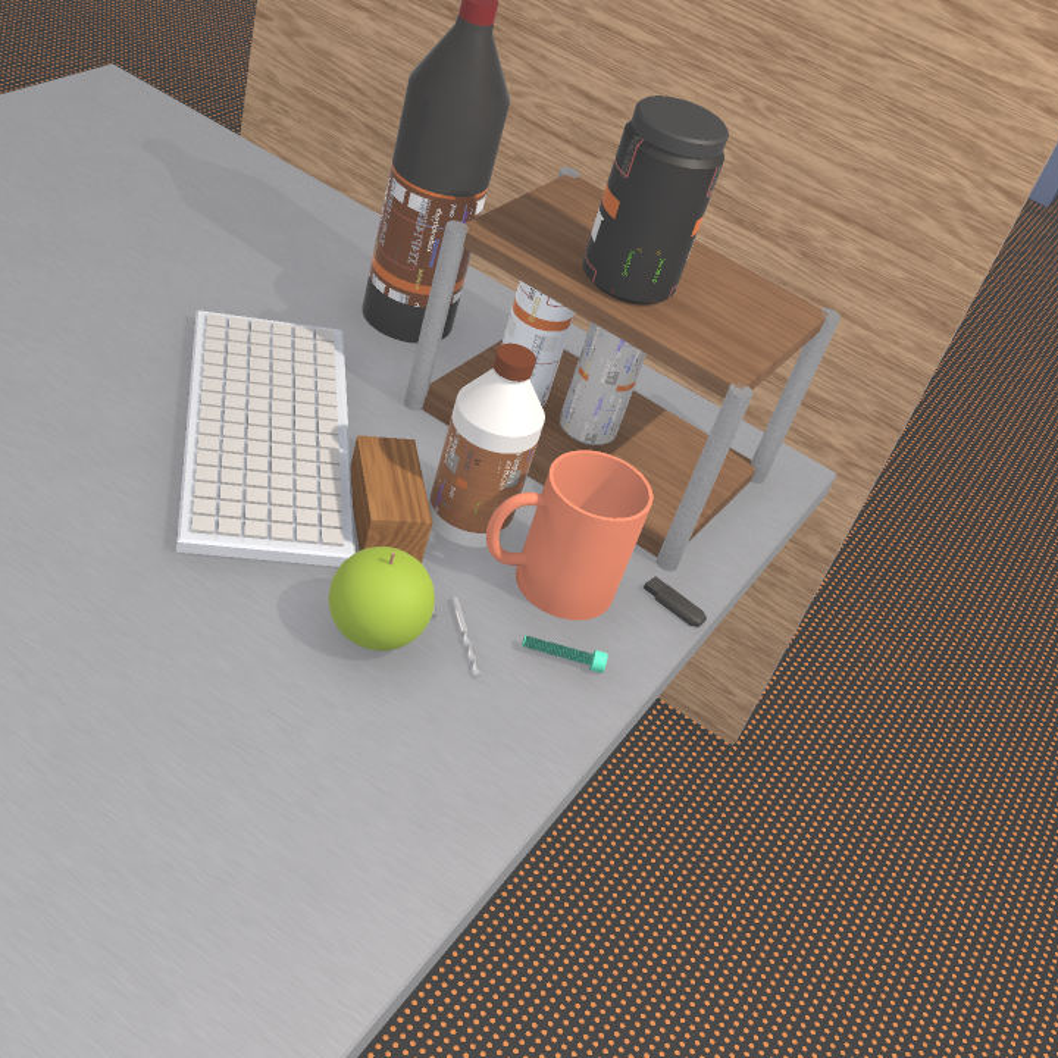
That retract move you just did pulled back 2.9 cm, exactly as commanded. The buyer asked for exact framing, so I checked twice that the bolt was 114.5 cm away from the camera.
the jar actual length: 17.2 cm
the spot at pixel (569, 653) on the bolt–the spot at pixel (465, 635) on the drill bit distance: 8.8 cm
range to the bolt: 114.5 cm
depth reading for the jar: 114.6 cm
